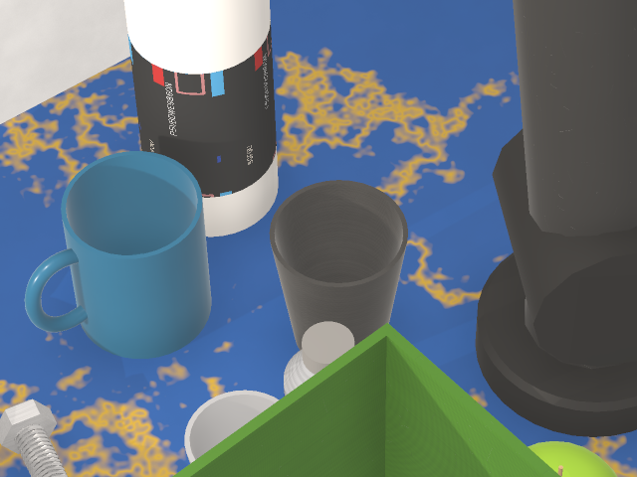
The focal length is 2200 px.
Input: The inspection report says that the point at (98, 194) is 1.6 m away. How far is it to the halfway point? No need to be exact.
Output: 0.8 m
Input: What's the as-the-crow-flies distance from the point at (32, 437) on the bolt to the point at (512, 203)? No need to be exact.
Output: 0.4 m
